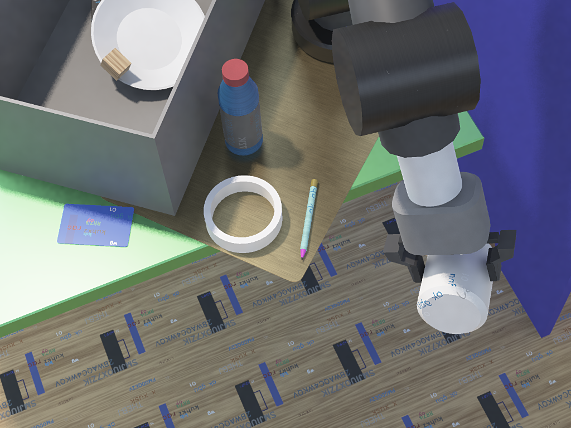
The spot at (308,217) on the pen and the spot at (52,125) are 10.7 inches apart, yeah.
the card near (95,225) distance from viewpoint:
42.5 inches
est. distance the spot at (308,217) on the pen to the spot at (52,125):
10.7 inches
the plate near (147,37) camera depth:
45.8 inches
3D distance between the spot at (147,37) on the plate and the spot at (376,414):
34 inches
